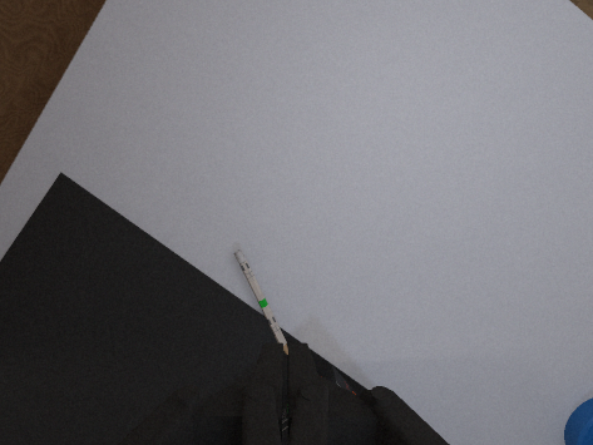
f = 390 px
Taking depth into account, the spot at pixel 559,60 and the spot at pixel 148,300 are 465 mm apart.
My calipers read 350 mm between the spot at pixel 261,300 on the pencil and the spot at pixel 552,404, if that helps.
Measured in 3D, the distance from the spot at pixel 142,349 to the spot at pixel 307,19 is 368 mm.
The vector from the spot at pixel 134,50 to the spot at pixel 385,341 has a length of 383 mm.
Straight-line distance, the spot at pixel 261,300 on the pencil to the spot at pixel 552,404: 350 mm.
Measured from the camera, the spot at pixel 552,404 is 445 mm away.
